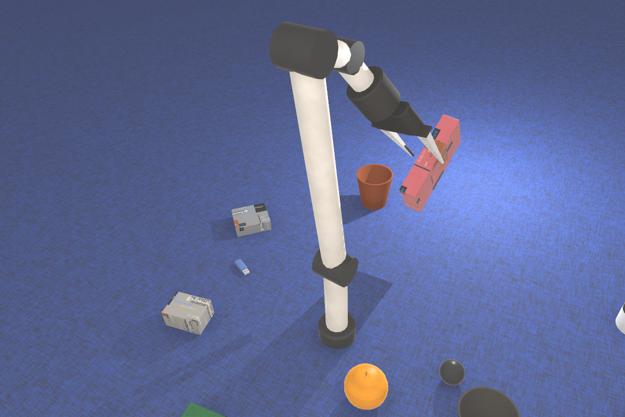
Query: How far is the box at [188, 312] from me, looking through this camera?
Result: Approx. 965 millimetres
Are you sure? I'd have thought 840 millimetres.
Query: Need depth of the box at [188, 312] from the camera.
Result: Approx. 965 millimetres
